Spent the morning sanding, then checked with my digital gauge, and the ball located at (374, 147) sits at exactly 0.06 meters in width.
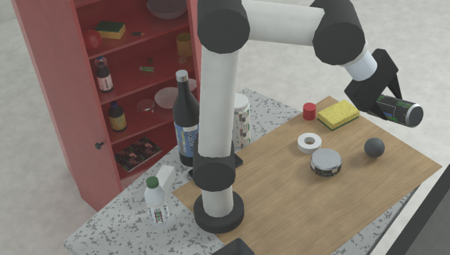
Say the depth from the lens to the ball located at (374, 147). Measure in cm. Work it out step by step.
Actual size ≈ 6.0 cm (as stated)
Edge pixels: (364, 147), (384, 147)
Size in the image = 384 − 364 = 20 px
Focal length ≈ 590 px
Distance from the camera = focal length × actual size / size in the image = 590 × 6.0 / 20 = 177.0 cm
